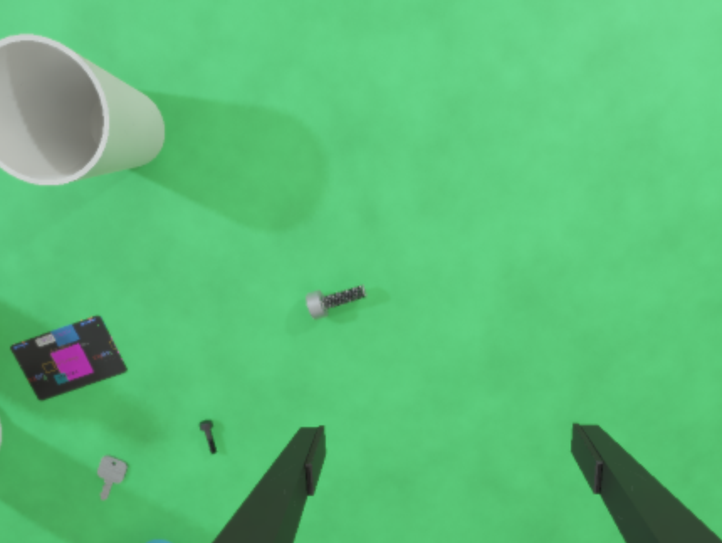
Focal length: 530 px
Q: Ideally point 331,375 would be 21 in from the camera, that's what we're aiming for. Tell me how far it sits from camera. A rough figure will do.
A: About 18 in
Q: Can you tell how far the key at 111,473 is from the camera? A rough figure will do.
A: About 19 in
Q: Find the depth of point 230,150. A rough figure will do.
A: About 17 in
